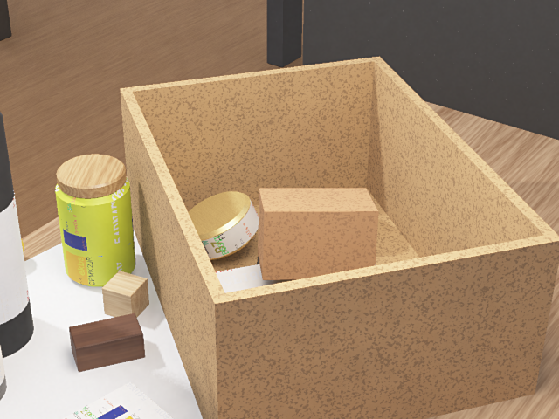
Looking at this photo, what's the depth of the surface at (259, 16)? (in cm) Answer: About 374.7 cm
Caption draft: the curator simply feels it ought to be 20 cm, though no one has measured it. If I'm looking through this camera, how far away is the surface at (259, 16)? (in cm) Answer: About 374.7 cm
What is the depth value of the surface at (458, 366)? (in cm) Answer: About 89.9 cm
